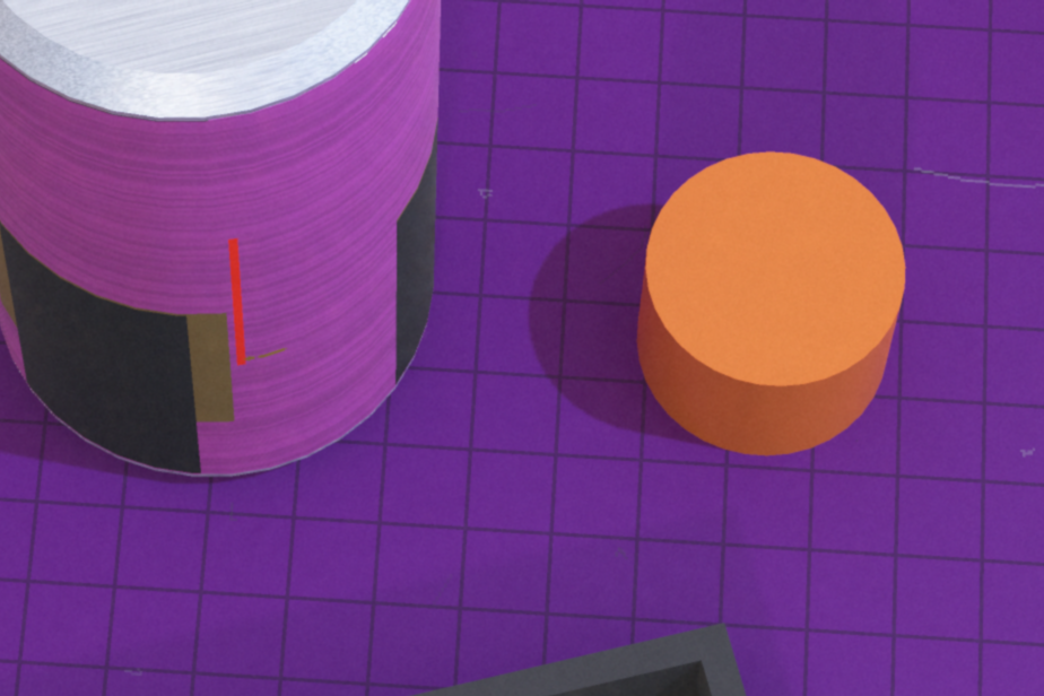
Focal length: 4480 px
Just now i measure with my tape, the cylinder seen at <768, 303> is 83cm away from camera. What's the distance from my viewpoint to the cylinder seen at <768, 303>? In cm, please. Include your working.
Distance ≈ 83.0 cm (your figure)
There's nothing to calculate: the depth is 83.0 cm.
